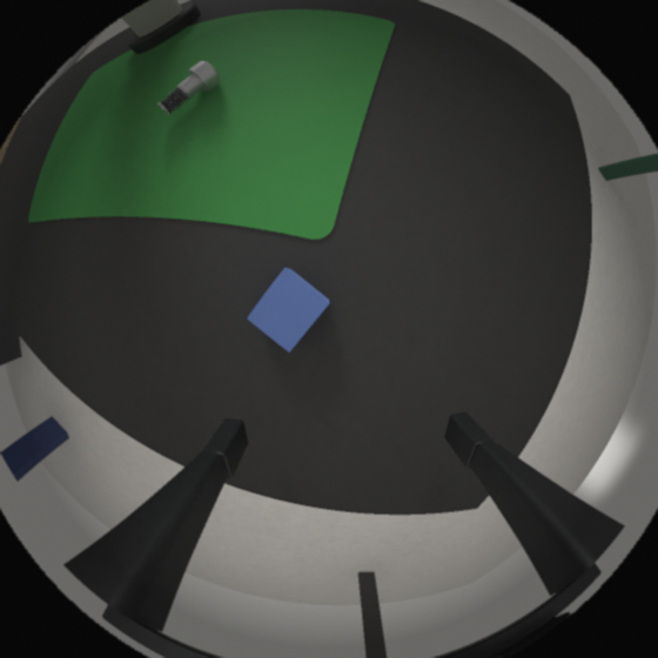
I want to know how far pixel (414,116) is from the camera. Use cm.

9.4

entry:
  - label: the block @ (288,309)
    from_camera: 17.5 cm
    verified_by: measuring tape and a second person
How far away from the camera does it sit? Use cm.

17.5

